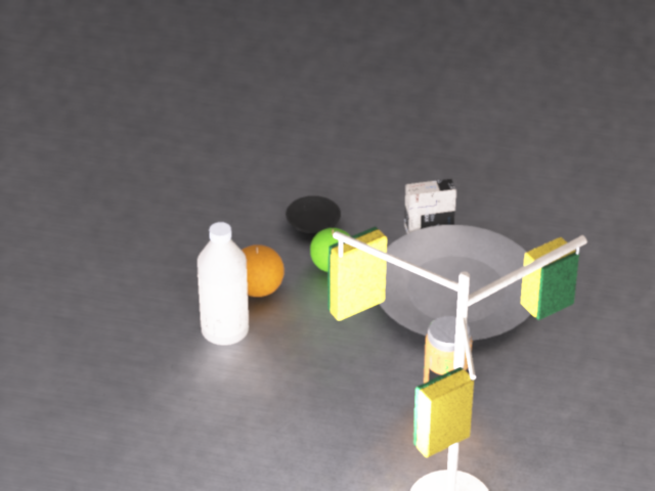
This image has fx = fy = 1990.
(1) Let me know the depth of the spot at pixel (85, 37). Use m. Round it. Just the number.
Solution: 3.4
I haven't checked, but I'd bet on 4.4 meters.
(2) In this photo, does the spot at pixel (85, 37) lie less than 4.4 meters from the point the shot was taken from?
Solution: yes
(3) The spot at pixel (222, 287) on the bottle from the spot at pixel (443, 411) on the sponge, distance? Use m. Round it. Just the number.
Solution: 0.6
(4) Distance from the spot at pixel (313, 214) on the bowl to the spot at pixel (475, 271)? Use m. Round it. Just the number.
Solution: 0.3
